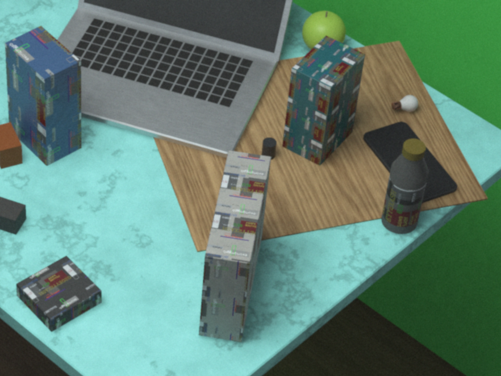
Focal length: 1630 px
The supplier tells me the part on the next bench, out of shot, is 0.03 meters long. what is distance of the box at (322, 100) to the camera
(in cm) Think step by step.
Actual span ≈ 18.1 cm
Endpoints: (312, 161), (332, 38)
Span in the image = √((332 - 312)² + (161 - 38)²) = 125 px
Depth = focal length × actual span / span in the image = 1630 × 18.1 / 125 = 236.0 cm
